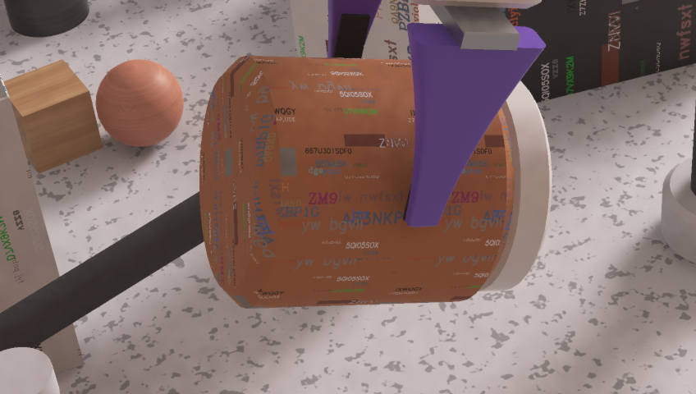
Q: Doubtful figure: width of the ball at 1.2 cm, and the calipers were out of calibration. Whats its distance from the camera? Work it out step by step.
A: Real size ≈ 5.5 cm
Edges: (96, 103), (183, 103)
Size in the image = 183 − 96 = 87 px
Focal length ≈ 1540 px
Distance = focal length × real size ÷ size in the image = 1540 × 5.5 ÷ 87 = 97.4 cm
